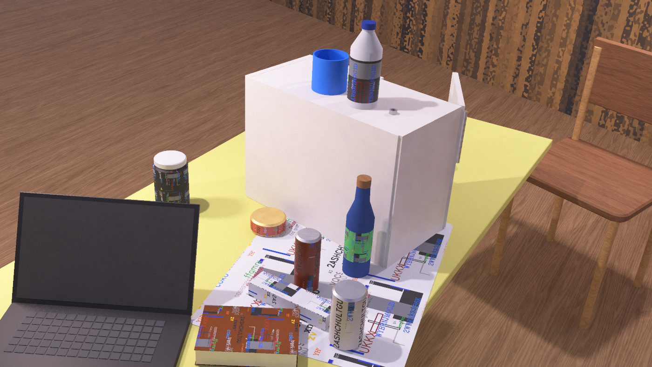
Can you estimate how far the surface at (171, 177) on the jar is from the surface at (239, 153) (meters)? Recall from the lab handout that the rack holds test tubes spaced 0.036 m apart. Around 0.39 m, point to point.
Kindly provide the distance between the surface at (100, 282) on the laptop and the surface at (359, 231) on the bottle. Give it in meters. About 0.53 m, straight-line.
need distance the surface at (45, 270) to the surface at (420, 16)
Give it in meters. Estimated: 3.76 m.
